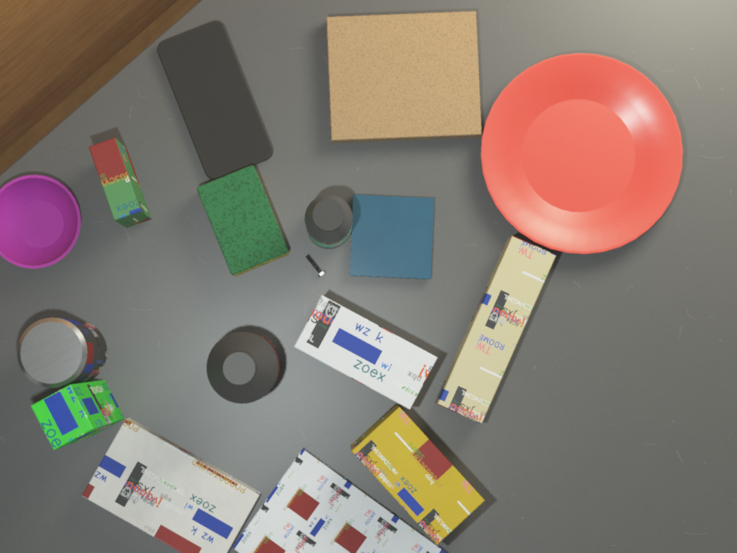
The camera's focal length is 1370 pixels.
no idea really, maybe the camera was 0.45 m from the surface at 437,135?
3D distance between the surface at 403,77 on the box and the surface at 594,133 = 0.21 m
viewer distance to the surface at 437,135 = 1.4 m
